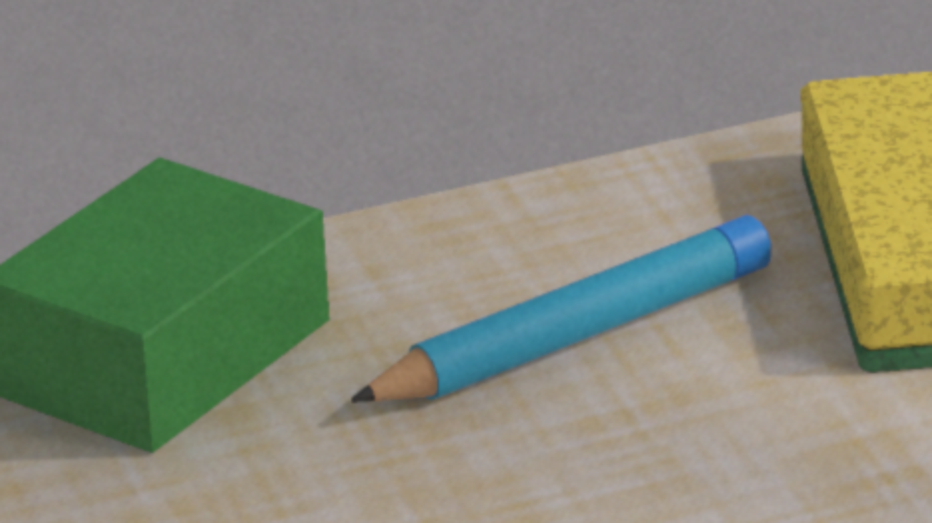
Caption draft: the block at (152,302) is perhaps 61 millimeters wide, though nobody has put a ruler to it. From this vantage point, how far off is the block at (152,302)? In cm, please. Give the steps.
Real size ≈ 8.2 cm
Opposite edges: (12, 401), (303, 204)
Size in the image = √((303 - 12)² + (401 - 204)²) = 351 px
Focal length ≈ 4460 px
Distance from the camera = focal length × real size / size in the image = 4460 × 8.2 / 351 = 104.2 cm
